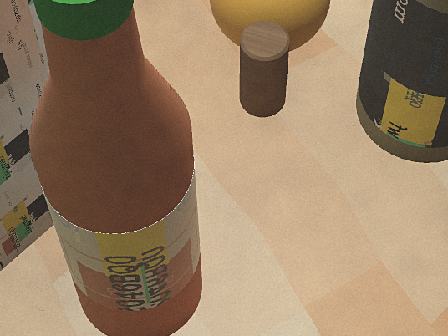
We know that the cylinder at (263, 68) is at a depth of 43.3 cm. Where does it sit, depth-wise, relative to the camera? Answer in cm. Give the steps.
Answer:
Depth ~ 43.3 cm, as given
No estimate is needed, so the answer is 43.3 cm.
